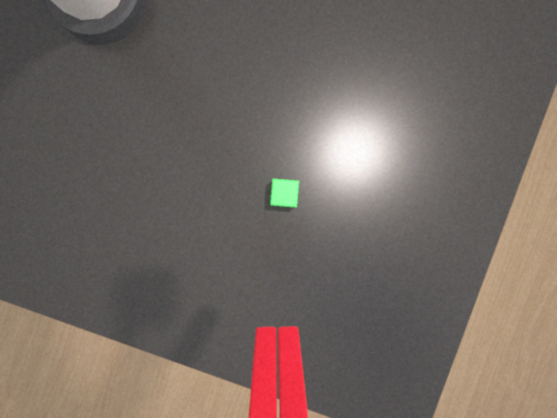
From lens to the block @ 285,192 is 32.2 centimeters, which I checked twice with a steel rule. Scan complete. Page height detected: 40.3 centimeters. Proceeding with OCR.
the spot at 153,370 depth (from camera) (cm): 140.6
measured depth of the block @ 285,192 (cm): 32.2
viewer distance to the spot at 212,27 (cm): 34.7
